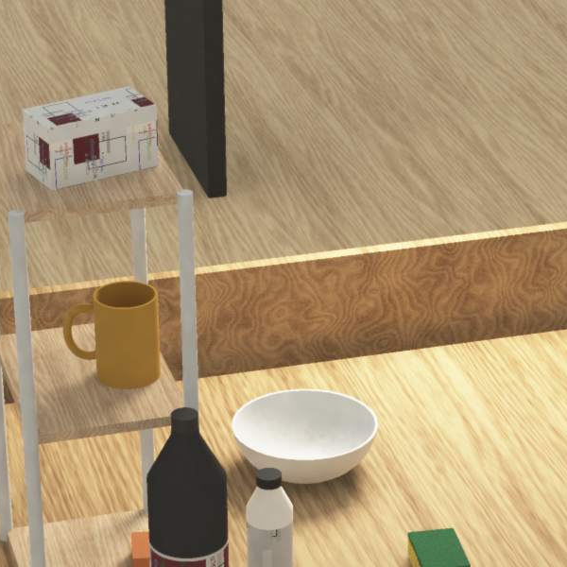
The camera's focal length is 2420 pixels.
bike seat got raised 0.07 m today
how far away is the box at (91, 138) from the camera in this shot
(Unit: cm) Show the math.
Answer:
Real size ≈ 14.4 cm
Edges: (25, 152), (156, 124)
Apparent size = √((156 − 25)² + (152 − 124)²) = 134 px
Depth = focal length × real size / apparent size = 2420 × 14.4 / 134 = 260.1 cm
